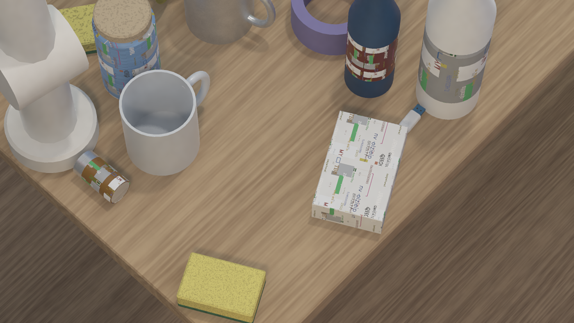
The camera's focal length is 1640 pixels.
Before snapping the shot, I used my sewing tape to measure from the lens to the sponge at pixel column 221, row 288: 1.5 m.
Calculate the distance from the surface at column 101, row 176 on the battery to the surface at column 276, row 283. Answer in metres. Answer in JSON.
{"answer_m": 0.19}
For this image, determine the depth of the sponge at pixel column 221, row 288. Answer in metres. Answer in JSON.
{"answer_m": 1.5}
